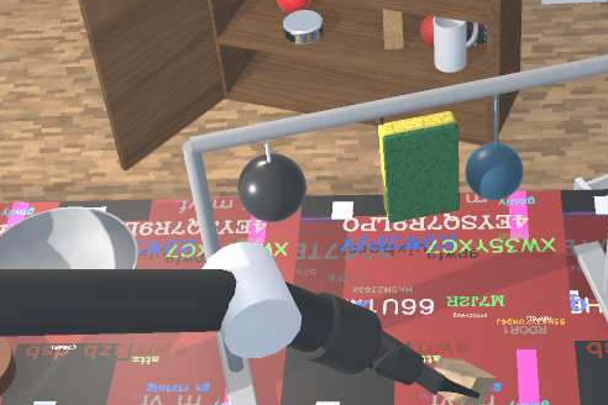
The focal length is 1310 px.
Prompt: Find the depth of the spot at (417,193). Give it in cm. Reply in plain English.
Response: Somewhere near 128 centimetres.

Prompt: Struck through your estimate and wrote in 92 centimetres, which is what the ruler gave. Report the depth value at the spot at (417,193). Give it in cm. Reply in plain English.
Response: That's 92 centimetres.

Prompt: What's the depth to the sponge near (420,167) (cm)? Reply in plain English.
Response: 90 centimetres.

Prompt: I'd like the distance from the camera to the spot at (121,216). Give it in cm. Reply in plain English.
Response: 119 centimetres.

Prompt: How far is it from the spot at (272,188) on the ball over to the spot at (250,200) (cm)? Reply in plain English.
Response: 2 centimetres

